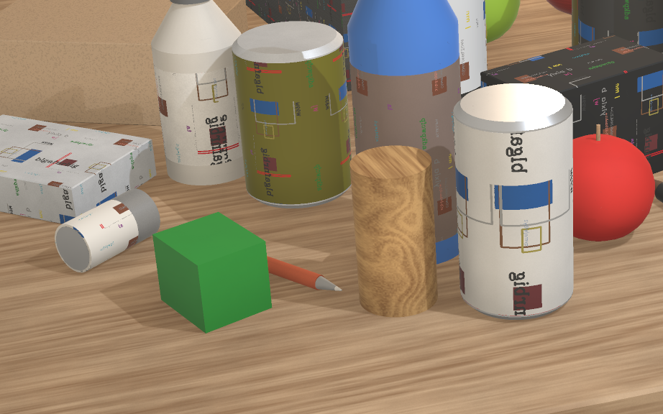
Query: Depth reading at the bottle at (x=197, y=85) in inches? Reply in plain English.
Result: In camera coordinates, the bottle at (x=197, y=85) has a depth of 40.3 in.
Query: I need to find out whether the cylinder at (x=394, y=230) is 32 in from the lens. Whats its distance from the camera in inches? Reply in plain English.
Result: The camera sees the cylinder at (x=394, y=230) at a depth of 33.2 in.
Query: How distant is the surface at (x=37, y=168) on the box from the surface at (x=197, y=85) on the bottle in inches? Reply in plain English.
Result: The straight-line distance between the surface at (x=197, y=85) on the bottle and the surface at (x=37, y=168) on the box is 4.8 in.
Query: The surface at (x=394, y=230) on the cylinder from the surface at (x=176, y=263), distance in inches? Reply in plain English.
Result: The Euclidean distance from the surface at (x=394, y=230) on the cylinder to the surface at (x=176, y=263) measures 5.1 in.
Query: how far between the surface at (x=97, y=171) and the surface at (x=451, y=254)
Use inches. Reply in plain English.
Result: The vector from the surface at (x=97, y=171) to the surface at (x=451, y=254) has a length of 10 in.
